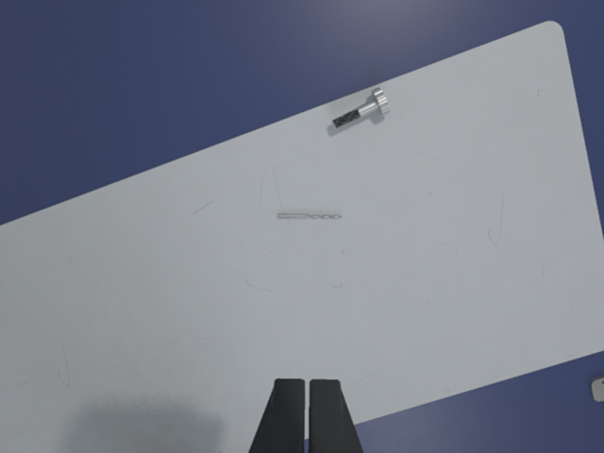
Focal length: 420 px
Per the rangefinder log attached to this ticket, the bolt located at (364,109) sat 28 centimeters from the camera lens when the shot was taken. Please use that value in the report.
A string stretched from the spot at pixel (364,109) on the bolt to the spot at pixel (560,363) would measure 26 centimeters.
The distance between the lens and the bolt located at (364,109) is 28 centimeters.
